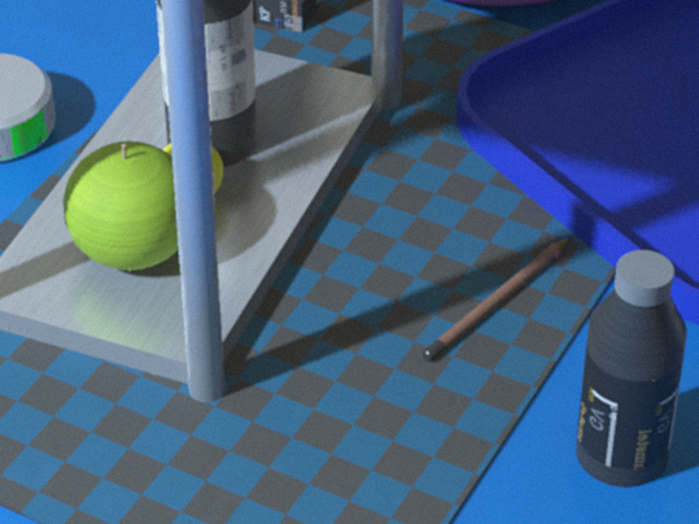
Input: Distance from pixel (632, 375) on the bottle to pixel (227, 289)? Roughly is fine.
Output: 27 cm
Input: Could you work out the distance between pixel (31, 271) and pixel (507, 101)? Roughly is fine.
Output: 36 cm
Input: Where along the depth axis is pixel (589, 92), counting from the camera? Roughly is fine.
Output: 141 cm
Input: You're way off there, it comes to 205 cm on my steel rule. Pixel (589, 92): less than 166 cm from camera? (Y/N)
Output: N
